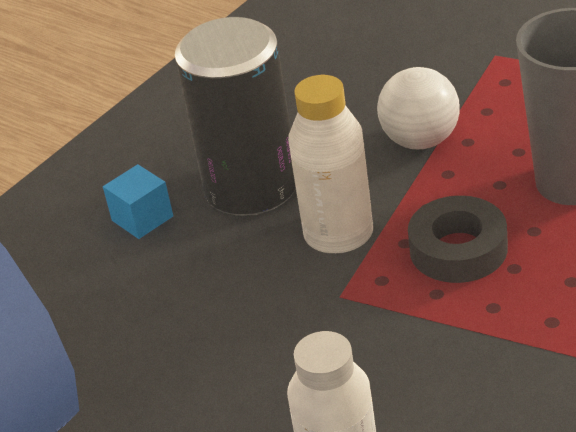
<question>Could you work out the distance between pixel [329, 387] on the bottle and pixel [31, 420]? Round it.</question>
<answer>36 cm</answer>
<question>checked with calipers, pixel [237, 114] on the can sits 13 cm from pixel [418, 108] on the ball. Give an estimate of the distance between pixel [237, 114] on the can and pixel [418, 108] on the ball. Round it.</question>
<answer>13 cm</answer>
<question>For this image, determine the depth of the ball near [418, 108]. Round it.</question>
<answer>96 cm</answer>
